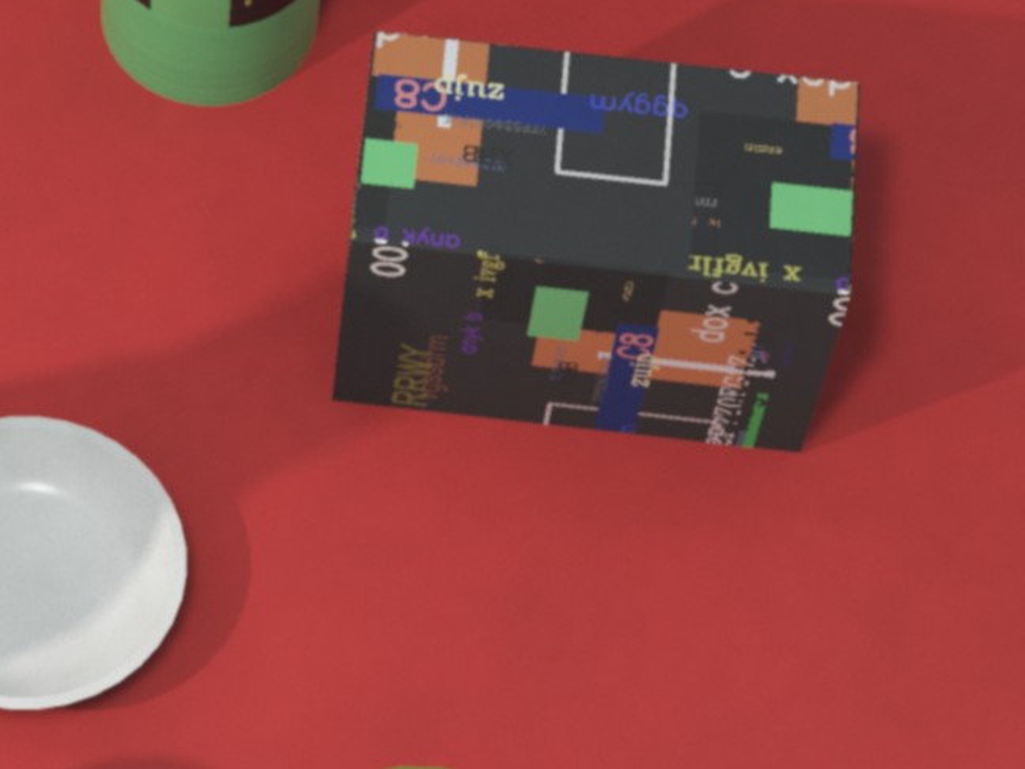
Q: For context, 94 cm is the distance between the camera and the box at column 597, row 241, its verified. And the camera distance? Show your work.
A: Depth ≈ 94.0 cm, as given
Answer: 94.0 cm
